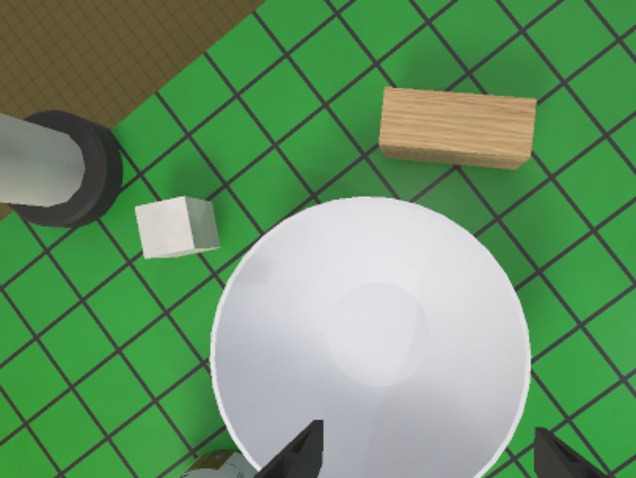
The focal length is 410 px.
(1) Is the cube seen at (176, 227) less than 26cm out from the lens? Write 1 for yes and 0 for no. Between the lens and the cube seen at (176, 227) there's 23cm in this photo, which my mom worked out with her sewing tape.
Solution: 1.
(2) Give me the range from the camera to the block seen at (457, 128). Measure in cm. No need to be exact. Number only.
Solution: 19
